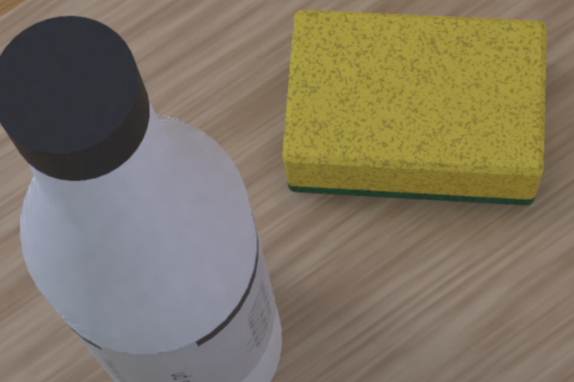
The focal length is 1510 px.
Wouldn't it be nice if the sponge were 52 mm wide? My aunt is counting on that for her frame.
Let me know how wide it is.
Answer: 86 mm or so.
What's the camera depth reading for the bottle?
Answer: 347 mm or so.
